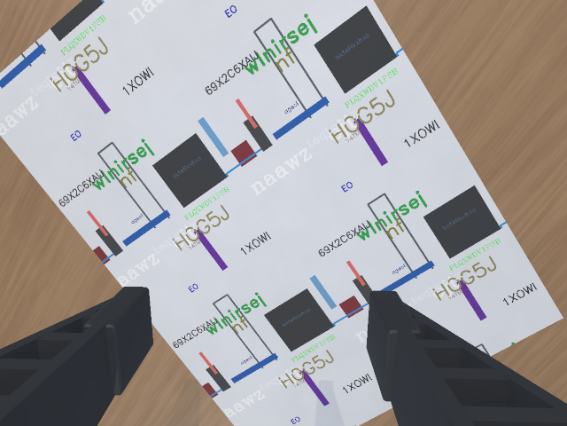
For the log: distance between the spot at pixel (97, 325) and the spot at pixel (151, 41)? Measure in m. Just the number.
0.162
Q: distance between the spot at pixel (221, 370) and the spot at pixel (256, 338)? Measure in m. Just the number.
0.033
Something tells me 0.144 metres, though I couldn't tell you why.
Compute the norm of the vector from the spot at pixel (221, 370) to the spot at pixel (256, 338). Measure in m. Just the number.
0.033
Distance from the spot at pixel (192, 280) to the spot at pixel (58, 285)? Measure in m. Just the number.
0.086
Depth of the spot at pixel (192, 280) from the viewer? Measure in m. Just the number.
0.228
